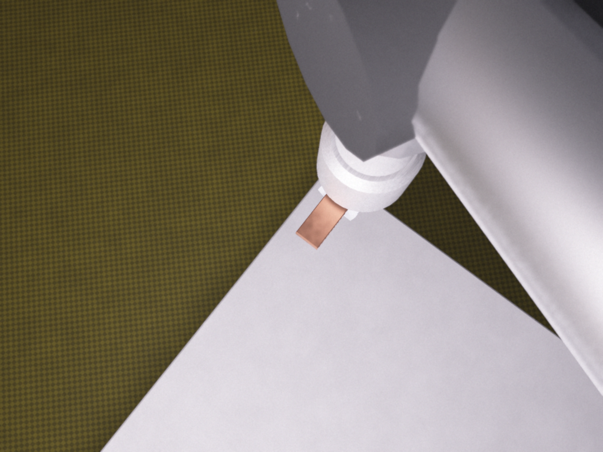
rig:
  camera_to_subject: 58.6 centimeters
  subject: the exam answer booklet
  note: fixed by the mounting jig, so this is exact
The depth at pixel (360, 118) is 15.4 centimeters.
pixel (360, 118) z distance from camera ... 15.4 centimeters
